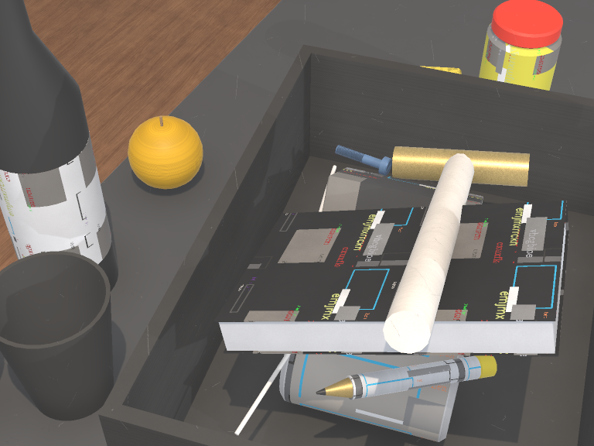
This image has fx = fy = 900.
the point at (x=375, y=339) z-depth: 54.1 centimetres
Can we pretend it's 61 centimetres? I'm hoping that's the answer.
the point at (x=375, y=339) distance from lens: 54.1 centimetres
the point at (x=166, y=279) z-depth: 76.4 centimetres
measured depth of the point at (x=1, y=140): 61.4 centimetres
